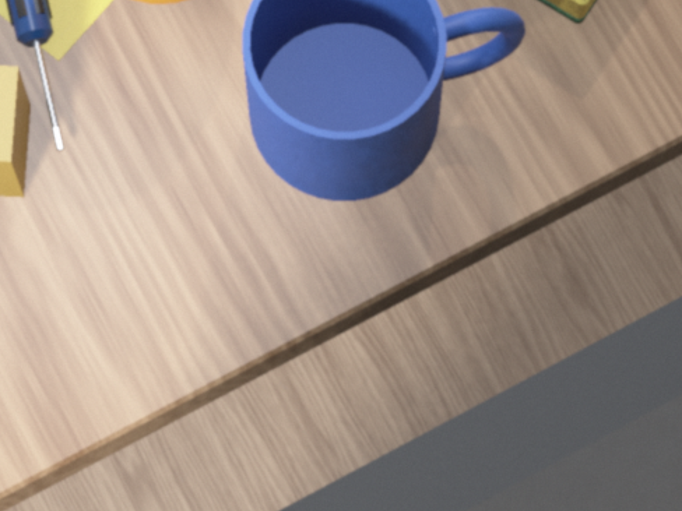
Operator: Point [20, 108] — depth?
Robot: The camera is 1.25 metres from point [20, 108].
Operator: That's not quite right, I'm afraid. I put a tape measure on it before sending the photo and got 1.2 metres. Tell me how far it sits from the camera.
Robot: It's 1.2 metres away.
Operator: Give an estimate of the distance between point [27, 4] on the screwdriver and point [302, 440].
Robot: I get 0.61 metres.
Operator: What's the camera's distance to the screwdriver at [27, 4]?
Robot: 1.23 metres.
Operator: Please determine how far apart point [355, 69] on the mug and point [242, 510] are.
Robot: Straight line: 0.6 metres.
